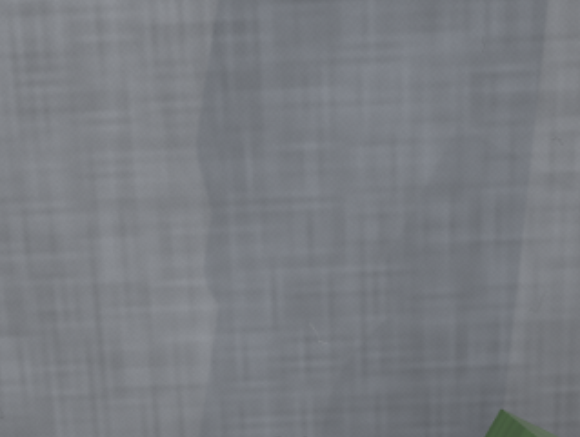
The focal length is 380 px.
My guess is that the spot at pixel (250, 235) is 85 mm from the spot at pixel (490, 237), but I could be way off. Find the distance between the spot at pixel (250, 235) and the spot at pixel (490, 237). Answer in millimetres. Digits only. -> 80
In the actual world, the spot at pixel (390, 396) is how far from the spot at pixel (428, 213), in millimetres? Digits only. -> 64
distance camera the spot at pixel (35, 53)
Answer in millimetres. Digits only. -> 121
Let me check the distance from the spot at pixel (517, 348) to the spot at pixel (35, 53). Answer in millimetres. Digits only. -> 188
